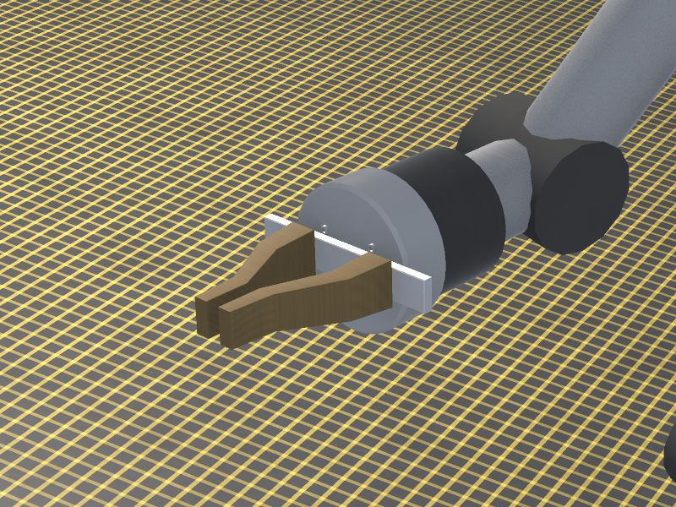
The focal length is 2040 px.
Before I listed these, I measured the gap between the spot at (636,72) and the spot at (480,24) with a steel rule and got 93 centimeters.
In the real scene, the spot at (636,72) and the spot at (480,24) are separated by 93 centimeters, point to point.
